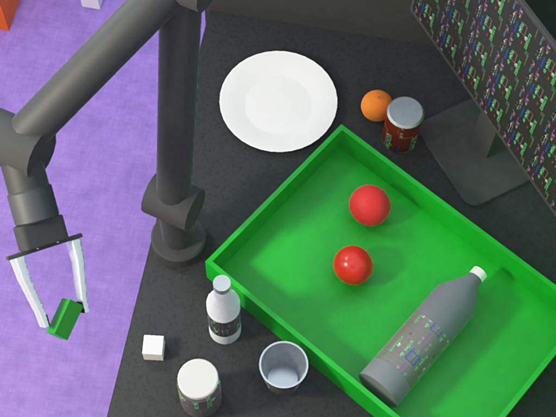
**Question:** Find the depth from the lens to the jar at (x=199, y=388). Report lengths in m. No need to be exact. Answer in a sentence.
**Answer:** Seen from the camera, the jar at (x=199, y=388) lies at a depth of 2 m.

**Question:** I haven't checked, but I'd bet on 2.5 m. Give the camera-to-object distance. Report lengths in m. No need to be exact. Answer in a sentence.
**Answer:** Relative to the camera, the jar at (x=199, y=388) sits at a depth of 2 m.

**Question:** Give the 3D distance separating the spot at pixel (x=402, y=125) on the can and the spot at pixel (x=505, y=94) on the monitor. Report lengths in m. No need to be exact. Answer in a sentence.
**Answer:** A straight line from the spot at pixel (x=402, y=125) on the can to the spot at pixel (x=505, y=94) on the monitor would be 0.2 m long.

